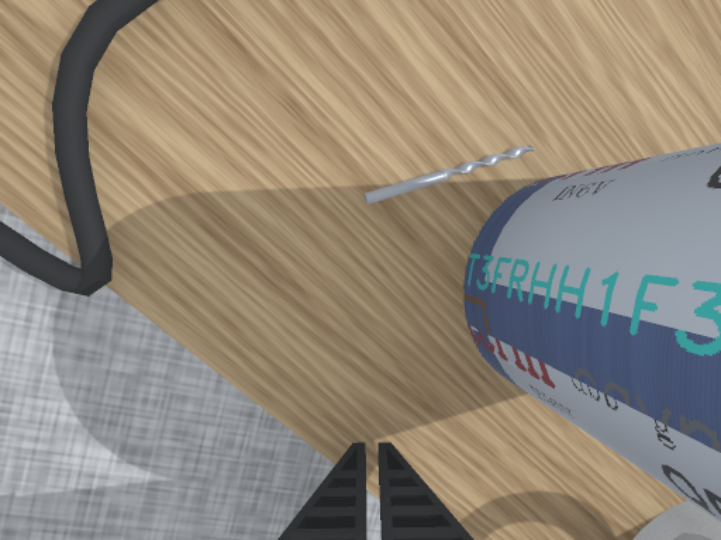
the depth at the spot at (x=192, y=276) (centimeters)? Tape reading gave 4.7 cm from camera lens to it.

Relative to the camera, the spot at (x=192, y=276) sits at a depth of 4.7 cm.

